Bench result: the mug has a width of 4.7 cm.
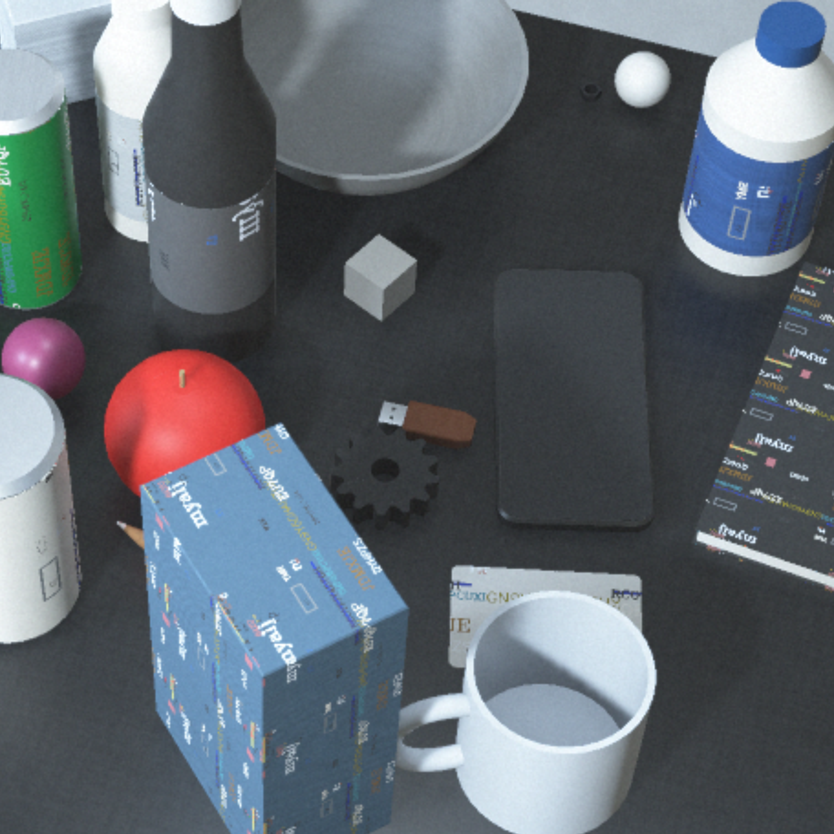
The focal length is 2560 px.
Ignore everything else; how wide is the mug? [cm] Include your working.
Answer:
Physical size ≈ 4.7 cm (given)
There's nothing to calculate: the width is 4.7 cm.
